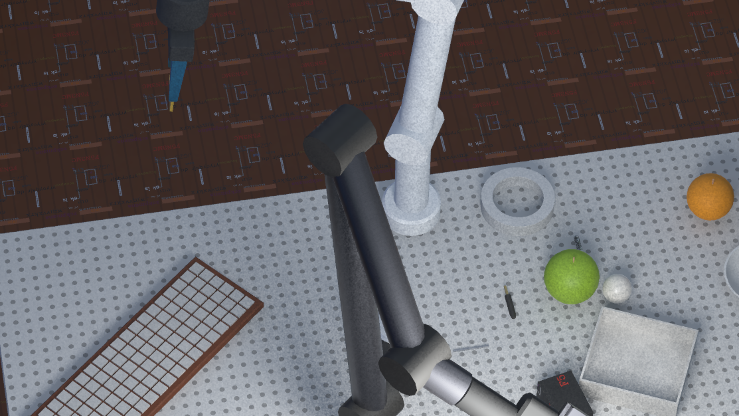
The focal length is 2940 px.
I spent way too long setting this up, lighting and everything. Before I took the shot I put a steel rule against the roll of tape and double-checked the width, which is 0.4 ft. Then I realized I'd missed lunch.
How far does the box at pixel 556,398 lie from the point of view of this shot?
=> 15.2 ft
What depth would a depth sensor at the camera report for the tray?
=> 15.6 ft
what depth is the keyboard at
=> 15.4 ft
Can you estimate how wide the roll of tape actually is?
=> 0.4 ft
